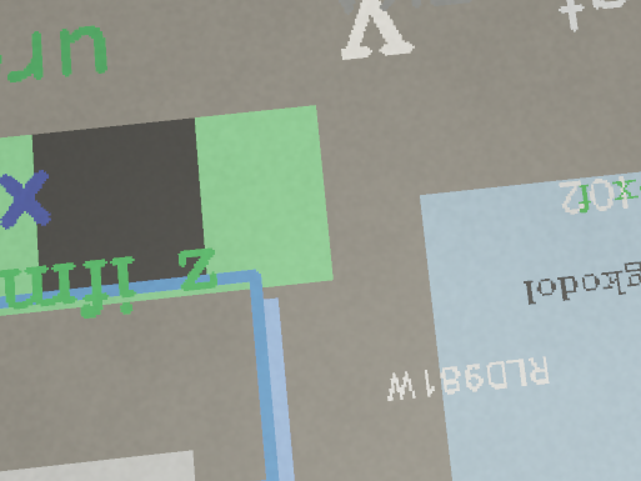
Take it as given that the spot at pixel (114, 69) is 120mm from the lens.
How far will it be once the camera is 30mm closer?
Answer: 90mm
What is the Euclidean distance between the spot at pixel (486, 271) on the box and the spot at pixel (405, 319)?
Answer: 8mm
